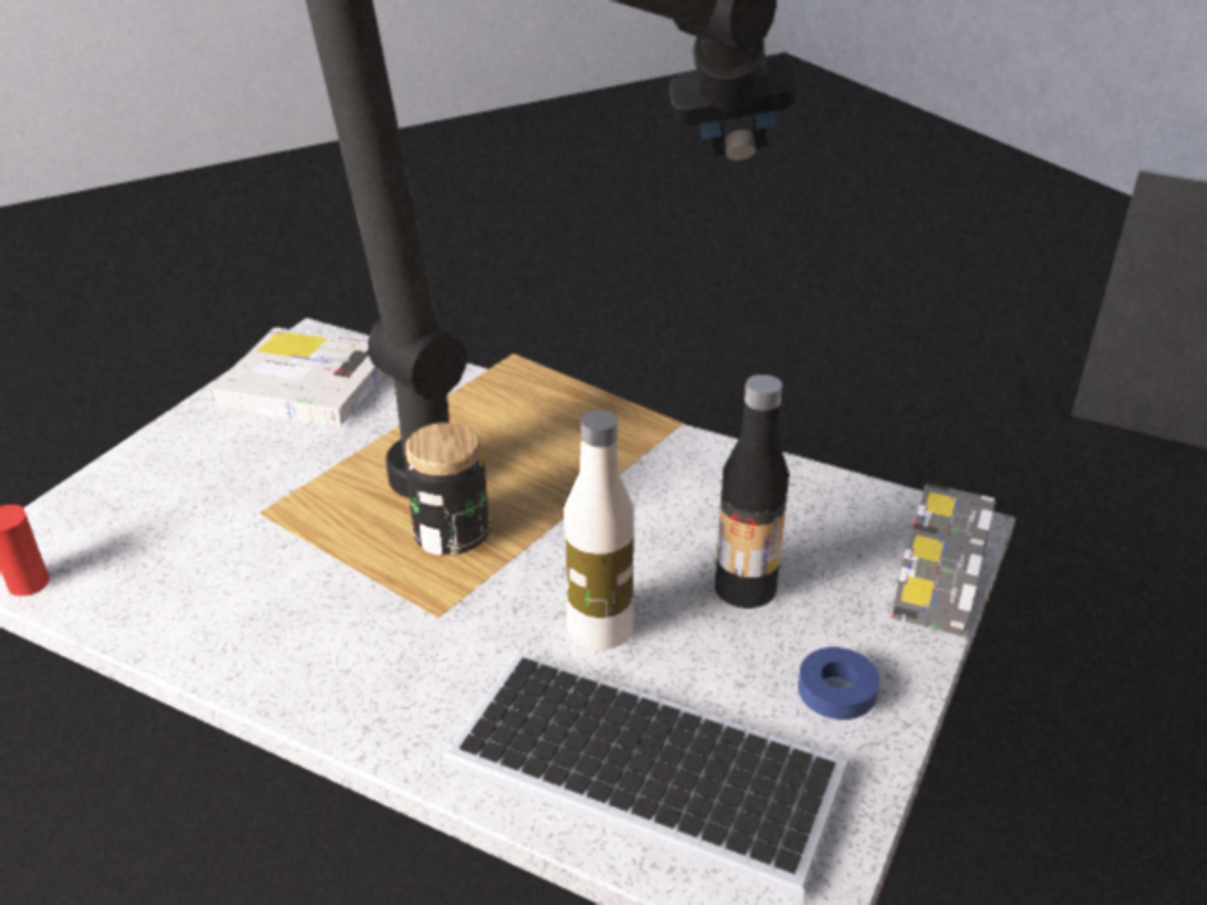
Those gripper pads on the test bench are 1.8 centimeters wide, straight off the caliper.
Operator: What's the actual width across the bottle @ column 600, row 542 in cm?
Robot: 5.6
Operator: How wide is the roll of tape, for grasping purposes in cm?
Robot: 6.8
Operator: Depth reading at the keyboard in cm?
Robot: 92.7
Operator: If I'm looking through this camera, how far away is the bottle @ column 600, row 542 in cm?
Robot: 98.4
